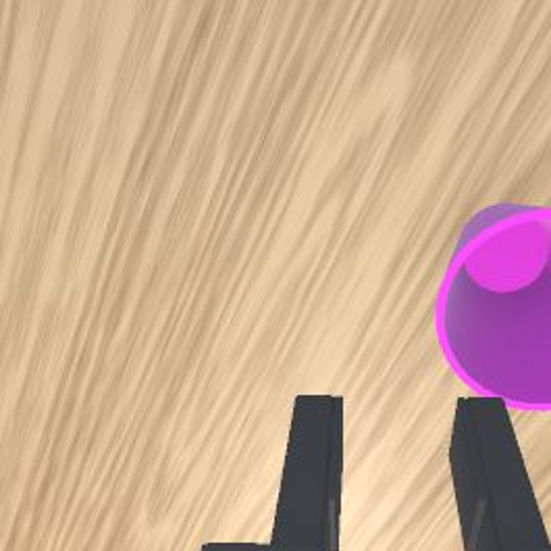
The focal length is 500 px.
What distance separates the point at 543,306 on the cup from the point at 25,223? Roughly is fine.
Roughly 30 cm.
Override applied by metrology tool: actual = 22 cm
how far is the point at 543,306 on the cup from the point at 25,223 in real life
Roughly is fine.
22 cm.
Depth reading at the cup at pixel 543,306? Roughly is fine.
Roughly 16 cm.
